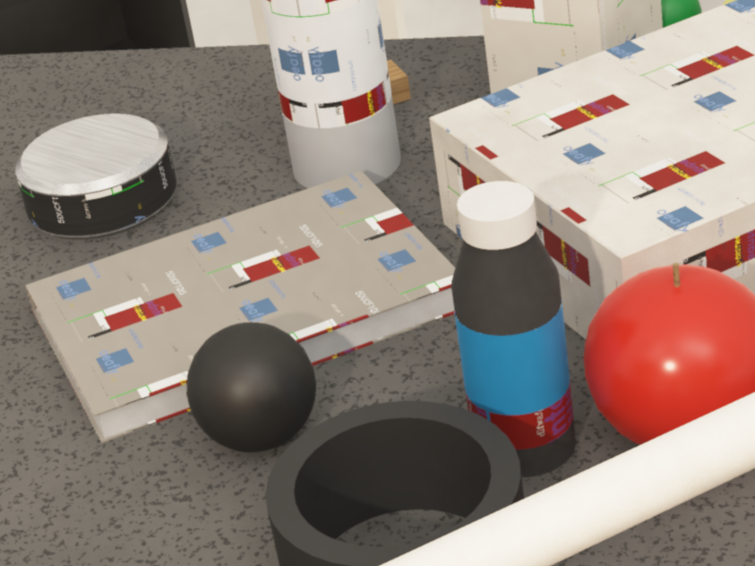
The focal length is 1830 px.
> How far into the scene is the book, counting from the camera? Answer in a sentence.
Measured from the camera, the book is 90.8 centimeters away.
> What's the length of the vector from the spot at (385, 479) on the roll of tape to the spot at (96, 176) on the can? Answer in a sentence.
The distance from the spot at (385, 479) on the roll of tape to the spot at (96, 176) on the can is 29.6 centimeters.
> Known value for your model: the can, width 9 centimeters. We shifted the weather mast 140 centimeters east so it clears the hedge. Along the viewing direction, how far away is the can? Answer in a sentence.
Relative to the camera, the can sits at a depth of 105.7 centimeters.
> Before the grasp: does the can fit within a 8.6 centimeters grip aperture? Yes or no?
No
